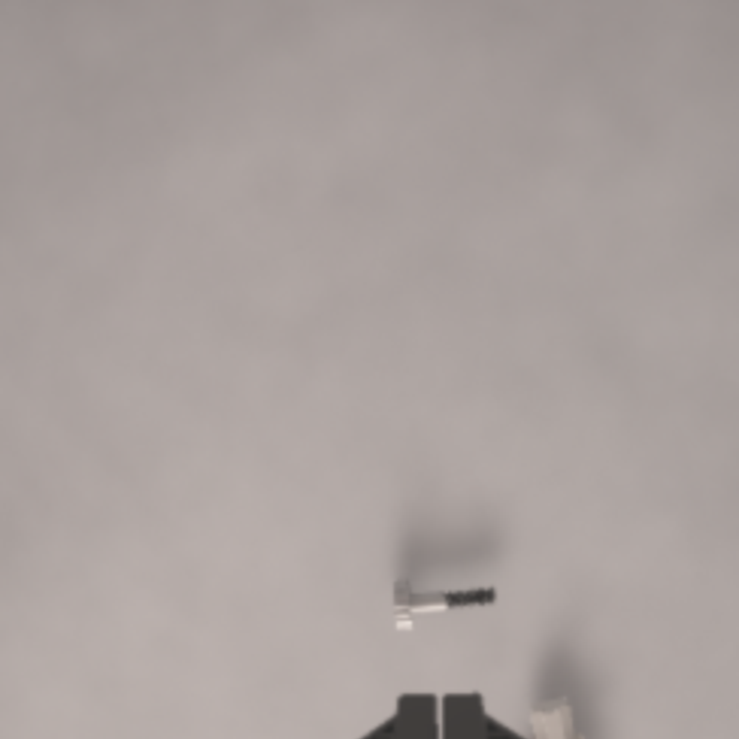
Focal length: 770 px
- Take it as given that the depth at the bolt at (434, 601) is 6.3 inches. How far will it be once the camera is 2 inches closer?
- That comes to 4.3 inches.
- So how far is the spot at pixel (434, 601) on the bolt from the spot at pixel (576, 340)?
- I get 2.6 inches.
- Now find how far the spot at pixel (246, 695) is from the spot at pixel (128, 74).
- Straight line: 6 inches.
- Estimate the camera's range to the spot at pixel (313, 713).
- The camera is 6.6 inches from the spot at pixel (313, 713).
